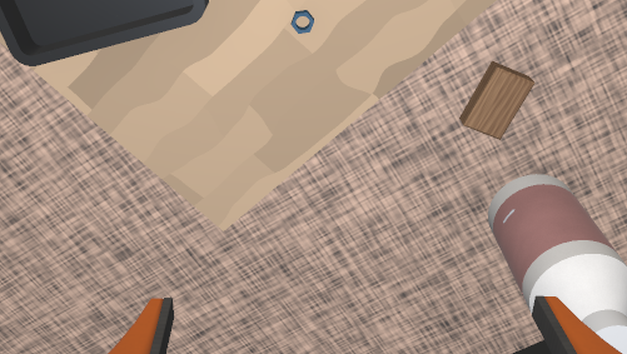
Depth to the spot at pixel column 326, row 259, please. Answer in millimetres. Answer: 513
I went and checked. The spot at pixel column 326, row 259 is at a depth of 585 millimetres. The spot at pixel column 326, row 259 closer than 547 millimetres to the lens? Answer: no
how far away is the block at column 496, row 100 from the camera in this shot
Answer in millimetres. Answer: 499
